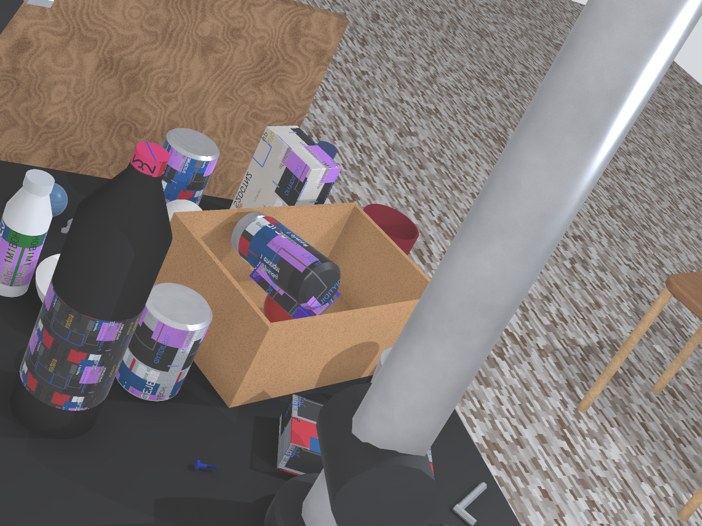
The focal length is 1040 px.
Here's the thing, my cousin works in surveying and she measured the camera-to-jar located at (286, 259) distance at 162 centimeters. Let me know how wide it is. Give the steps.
Depth = 162.0 cm (your figure)
Edges: (270, 278), (302, 239)
Size in pixels = sqrt((302 - 270)**2 + (278 - 239)**2) = 50 px
True size = depth * size in pixels / focal length = 162.0 * 50 / 1040 = 7.8 cm
